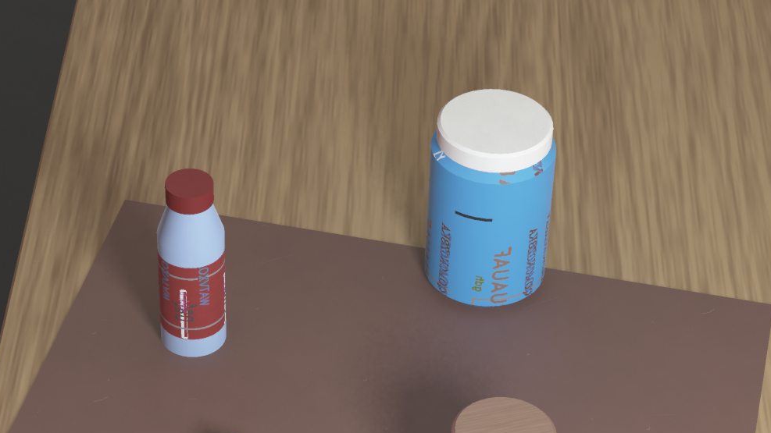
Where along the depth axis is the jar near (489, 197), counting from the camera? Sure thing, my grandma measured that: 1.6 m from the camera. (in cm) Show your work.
Distance from the camera = 160.0 cm (given)
Answer: 160.0 cm
